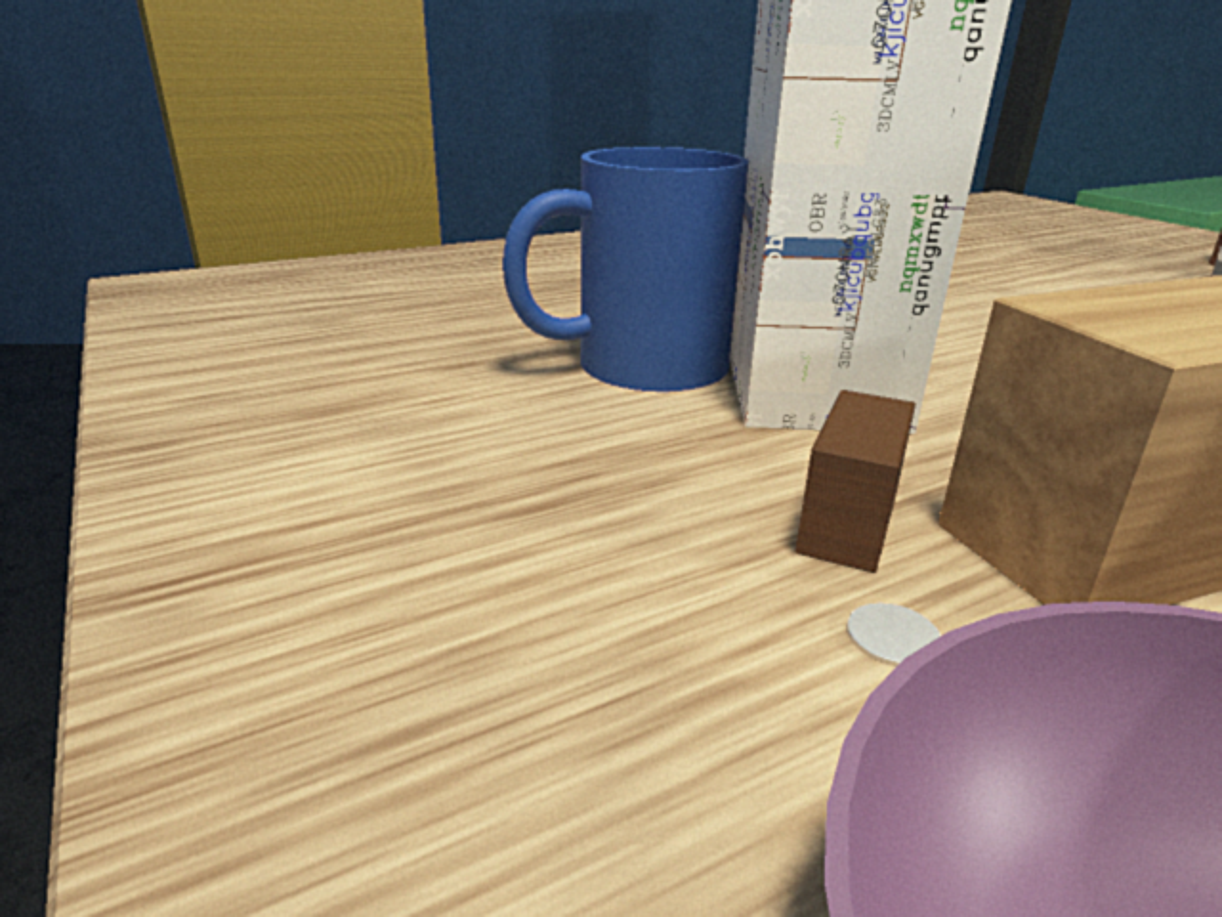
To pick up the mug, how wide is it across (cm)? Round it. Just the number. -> 10
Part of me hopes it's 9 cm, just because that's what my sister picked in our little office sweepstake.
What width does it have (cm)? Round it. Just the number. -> 10
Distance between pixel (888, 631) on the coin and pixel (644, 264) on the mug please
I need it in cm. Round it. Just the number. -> 18
